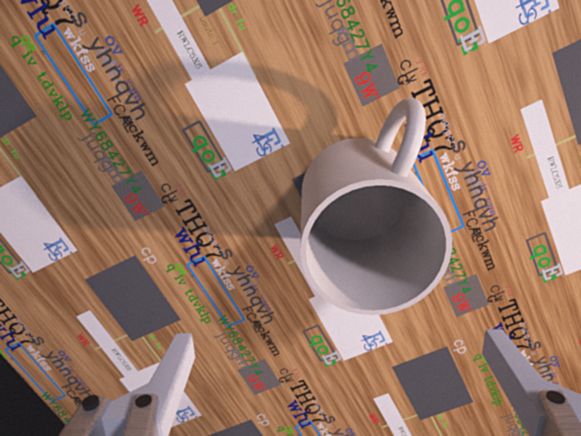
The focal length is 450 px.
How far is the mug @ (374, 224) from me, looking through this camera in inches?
13 inches
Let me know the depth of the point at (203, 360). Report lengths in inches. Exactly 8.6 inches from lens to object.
8.6 inches
